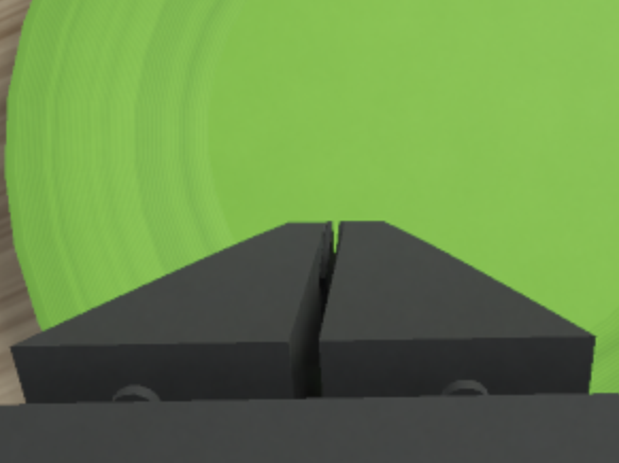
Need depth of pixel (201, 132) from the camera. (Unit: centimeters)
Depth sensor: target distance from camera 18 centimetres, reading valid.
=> 18
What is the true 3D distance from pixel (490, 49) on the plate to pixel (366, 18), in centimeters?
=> 3
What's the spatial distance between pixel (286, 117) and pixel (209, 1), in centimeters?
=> 3
